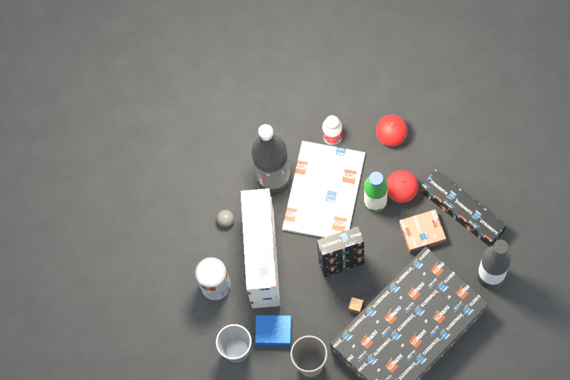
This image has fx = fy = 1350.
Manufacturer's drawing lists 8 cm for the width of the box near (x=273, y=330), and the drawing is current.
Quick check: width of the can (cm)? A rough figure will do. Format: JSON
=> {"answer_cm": 6}
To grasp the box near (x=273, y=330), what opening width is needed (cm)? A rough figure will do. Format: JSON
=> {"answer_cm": 8}
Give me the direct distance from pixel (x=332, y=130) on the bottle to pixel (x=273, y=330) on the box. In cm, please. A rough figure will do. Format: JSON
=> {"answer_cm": 48}
